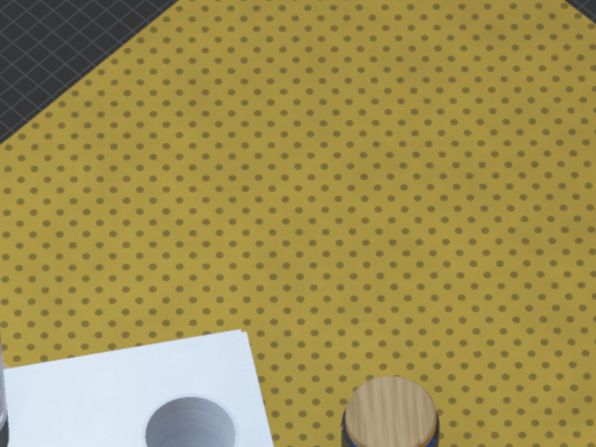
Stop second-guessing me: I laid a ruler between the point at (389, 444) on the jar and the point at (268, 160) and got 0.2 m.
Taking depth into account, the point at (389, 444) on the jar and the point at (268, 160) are 0.2 m apart.
